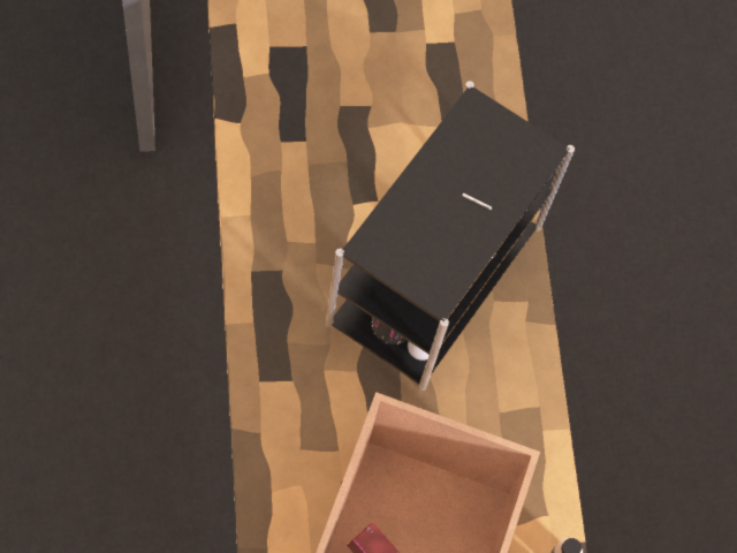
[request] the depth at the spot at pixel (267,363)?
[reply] approx. 2.66 meters
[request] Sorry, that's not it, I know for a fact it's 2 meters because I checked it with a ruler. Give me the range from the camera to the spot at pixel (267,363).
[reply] 2 meters
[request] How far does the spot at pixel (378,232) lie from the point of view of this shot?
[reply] approx. 1.83 meters
